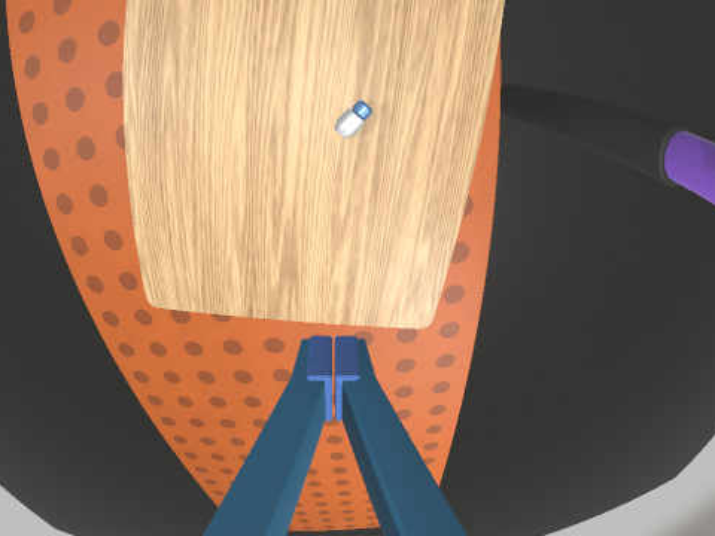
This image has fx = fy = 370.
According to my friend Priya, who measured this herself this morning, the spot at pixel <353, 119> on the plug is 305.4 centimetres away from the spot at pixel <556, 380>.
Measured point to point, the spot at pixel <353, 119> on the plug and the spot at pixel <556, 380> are 305.4 centimetres apart.
